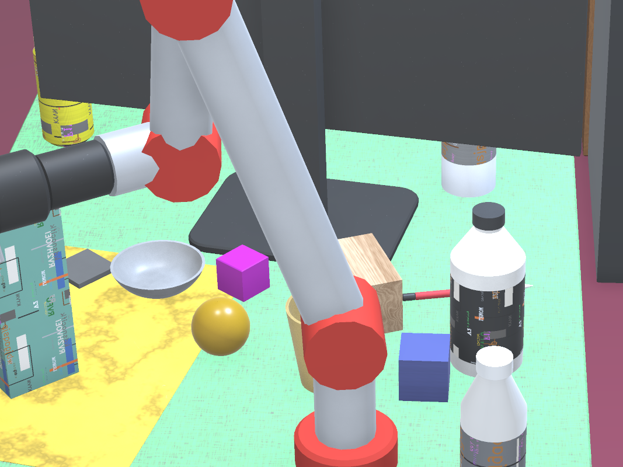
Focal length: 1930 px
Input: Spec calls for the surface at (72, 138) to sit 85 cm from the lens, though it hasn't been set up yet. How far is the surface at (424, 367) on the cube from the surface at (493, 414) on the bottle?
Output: 21 cm
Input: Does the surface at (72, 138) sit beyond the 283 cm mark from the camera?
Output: No
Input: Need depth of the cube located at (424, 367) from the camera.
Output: 176 cm
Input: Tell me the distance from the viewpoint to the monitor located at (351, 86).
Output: 197 cm
